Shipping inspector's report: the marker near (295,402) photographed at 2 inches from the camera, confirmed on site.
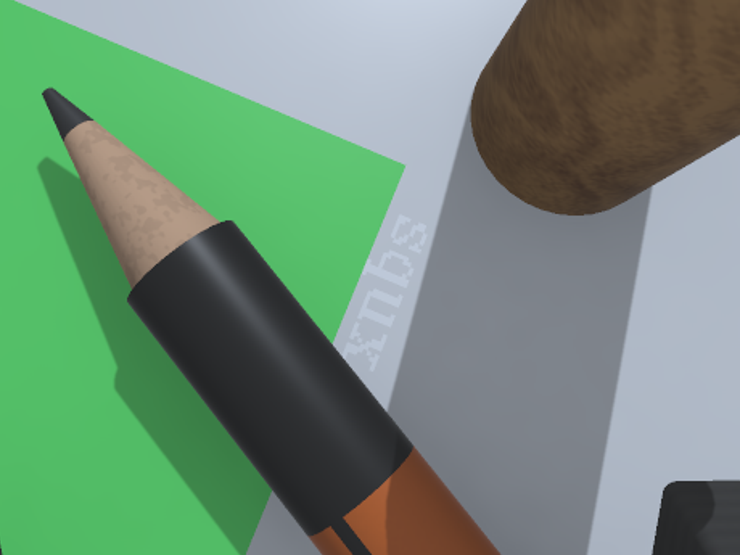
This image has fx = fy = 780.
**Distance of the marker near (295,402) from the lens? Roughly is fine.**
2 inches

